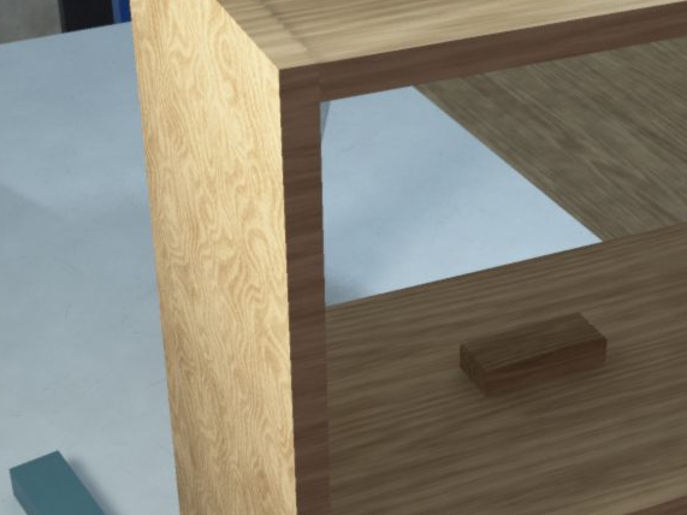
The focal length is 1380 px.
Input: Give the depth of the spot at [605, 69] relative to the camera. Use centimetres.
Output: That's 410.9 centimetres.
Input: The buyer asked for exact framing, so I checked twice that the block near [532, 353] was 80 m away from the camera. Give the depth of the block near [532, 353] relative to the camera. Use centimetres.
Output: 80 m can't be right. It looks like about 80.5 centimetres.
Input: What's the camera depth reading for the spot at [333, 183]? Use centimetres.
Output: That's 164.1 centimetres.
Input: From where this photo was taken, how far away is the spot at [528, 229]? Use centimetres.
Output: 154.4 centimetres or so.
